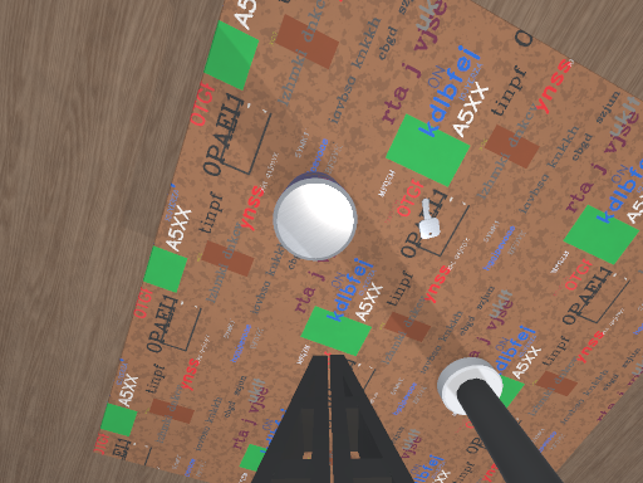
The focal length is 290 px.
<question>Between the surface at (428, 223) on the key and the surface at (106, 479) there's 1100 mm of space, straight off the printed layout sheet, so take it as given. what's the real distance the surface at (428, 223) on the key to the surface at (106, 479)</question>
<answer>1100 mm.</answer>
